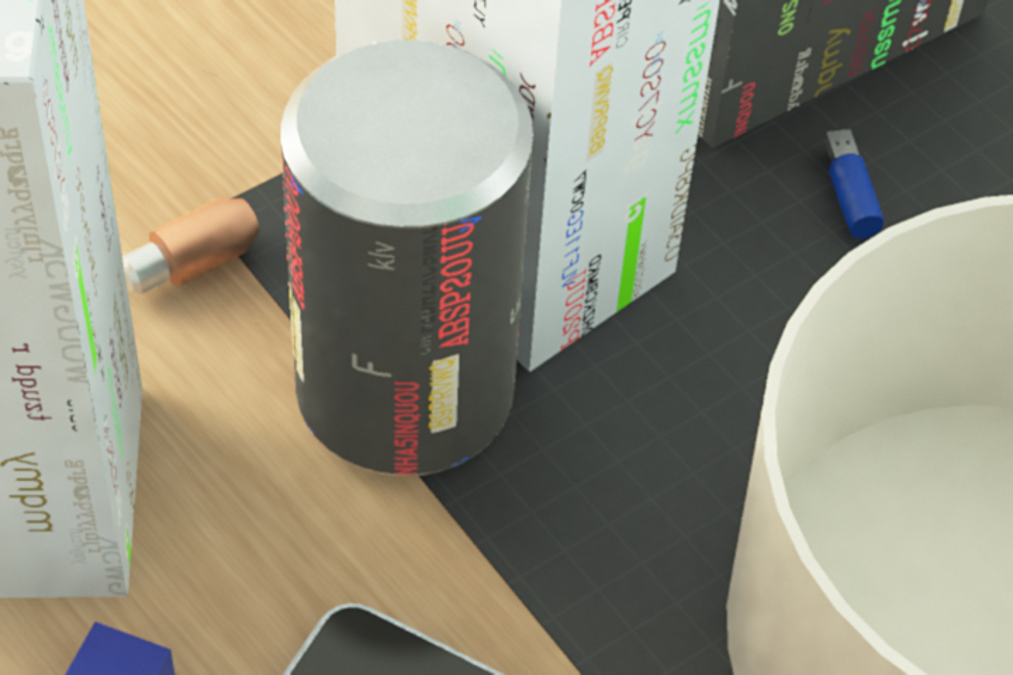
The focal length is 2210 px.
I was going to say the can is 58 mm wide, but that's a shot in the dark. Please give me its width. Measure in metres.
Around 0.063 m.
